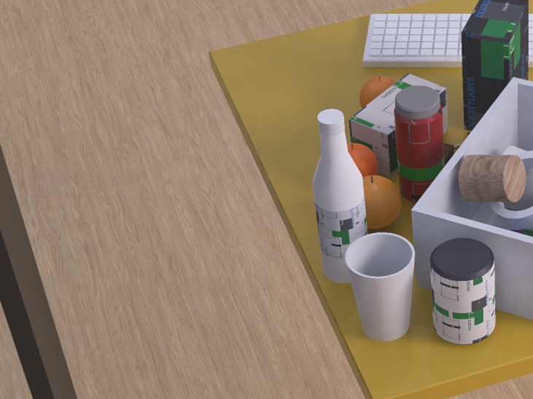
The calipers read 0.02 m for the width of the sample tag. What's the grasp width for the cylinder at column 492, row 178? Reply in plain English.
Maybe 0.06 m.
